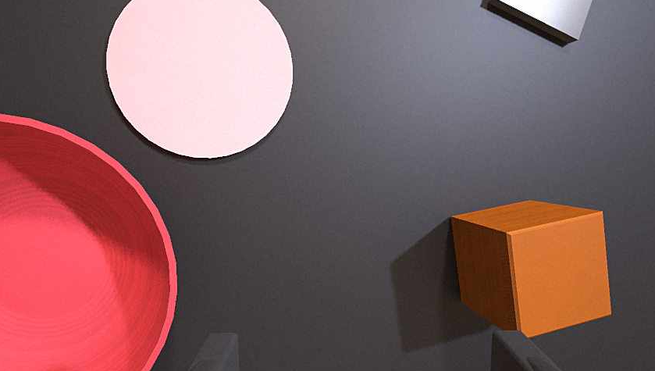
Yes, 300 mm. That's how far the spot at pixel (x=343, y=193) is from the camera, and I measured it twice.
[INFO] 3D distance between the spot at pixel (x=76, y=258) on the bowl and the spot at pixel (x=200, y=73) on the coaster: 147 mm
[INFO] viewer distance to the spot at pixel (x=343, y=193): 300 mm
